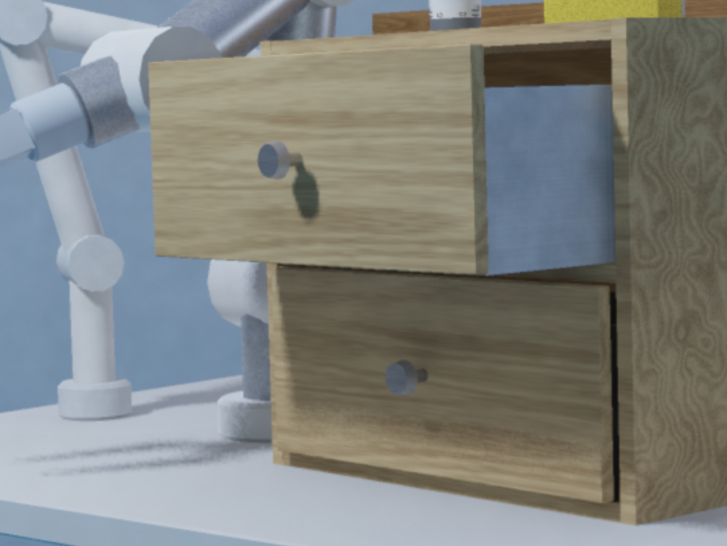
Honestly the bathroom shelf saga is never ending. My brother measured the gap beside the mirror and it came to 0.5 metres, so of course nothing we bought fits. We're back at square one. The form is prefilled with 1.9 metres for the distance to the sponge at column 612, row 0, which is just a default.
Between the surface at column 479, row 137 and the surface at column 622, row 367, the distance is 0.2 metres.
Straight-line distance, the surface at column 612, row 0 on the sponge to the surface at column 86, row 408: 0.74 metres.
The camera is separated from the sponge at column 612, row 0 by 1.62 metres.
